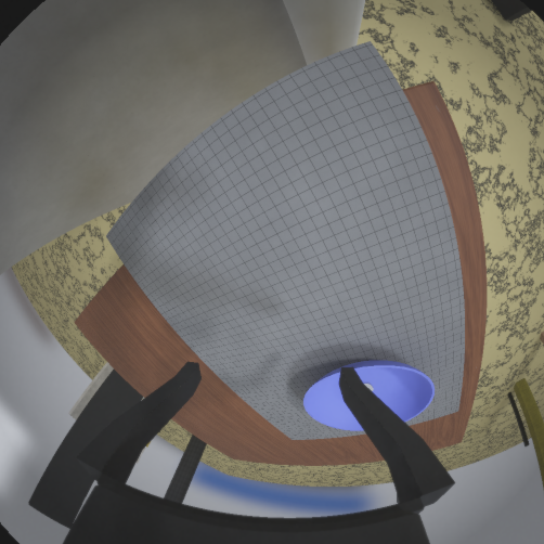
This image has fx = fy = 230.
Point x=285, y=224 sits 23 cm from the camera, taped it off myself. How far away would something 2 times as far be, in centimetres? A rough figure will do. 46 cm
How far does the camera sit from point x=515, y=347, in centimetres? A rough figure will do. ~93 cm
